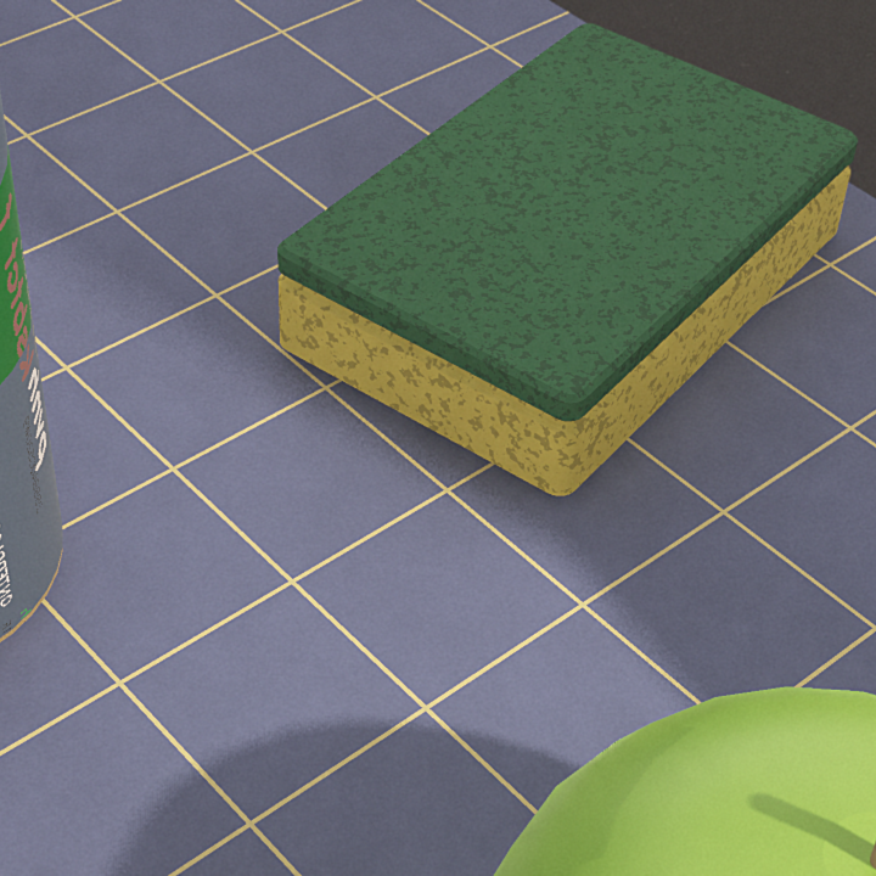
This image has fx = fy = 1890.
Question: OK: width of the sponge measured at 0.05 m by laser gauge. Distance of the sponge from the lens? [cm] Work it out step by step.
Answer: Physical size: about 5.0 cm (your figure)
Opposite edges: (449, 120), (696, 370)
Size in pixels = sqrt((696 - 449)^2 + (370 - 120)^2) = 351 px
Distance from the camera = focal length * physical size / size in pixels = 1890 * 5.0 / 351 = 26.9 cm
